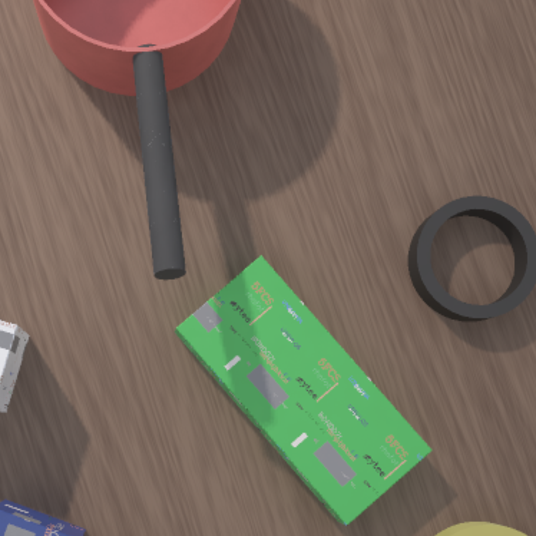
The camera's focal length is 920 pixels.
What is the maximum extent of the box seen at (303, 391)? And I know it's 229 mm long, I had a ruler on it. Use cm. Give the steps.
Real size ≈ 22.9 cm, as given
So the length is 22.9 cm.
